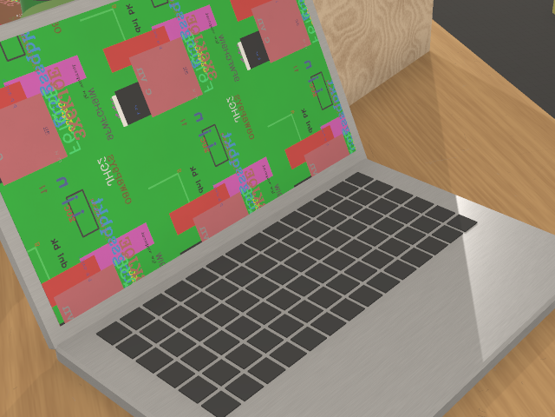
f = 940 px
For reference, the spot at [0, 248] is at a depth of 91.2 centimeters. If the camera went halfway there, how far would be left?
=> 45.6 centimeters
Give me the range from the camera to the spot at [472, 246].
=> Around 87.3 centimeters
